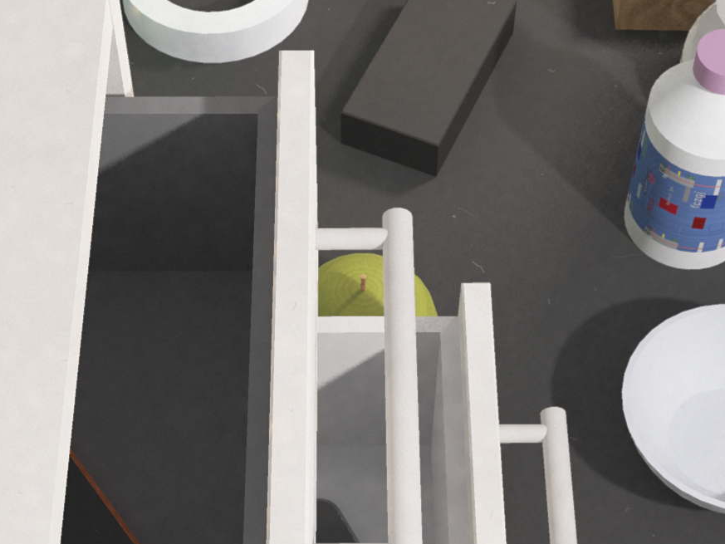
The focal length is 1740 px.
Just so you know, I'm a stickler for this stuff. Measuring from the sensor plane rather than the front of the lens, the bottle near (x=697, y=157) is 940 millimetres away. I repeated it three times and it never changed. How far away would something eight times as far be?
7520 millimetres
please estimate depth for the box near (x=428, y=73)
1067 millimetres
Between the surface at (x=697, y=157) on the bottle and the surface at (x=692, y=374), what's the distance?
122 millimetres
